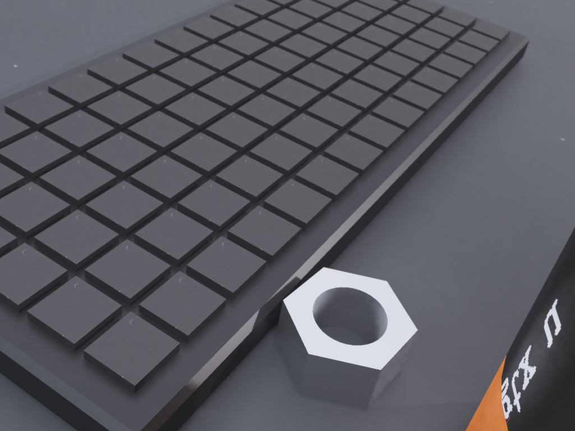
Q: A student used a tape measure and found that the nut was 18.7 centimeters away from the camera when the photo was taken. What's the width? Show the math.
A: Depth = 18.7 cm (given)
Edge pixels: (278, 323), (408, 352)
Apparent size = √((408 - 278)² + (352 - 323)²) = 133 px
Focal length ≈ 690 px
Actual size = depth × apparent size / focal length = 18.7 × 133 / 690 = 3.6 cm
